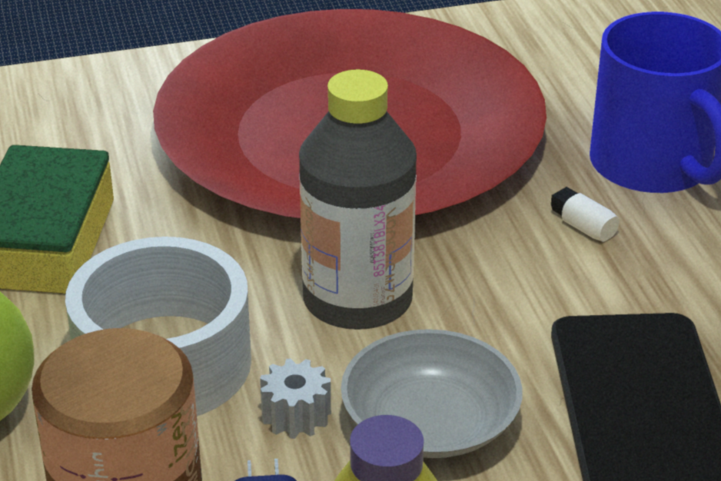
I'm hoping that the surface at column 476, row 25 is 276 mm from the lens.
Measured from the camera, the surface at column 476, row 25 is 1128 mm away.
